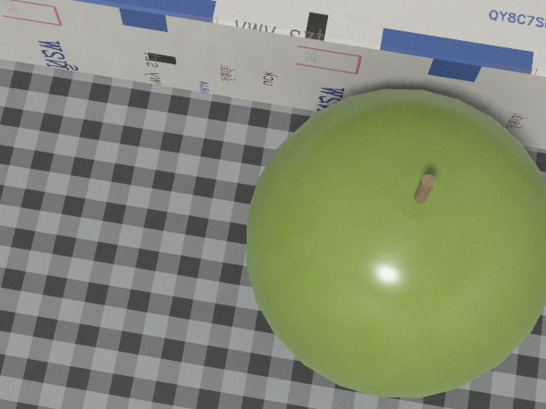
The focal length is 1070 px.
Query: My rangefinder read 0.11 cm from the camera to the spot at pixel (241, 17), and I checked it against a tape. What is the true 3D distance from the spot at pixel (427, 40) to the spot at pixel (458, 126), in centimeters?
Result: about 3 cm
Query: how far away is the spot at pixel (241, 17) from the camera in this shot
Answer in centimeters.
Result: About 25 cm, going by the photo. Is 0.11 cm a typo?
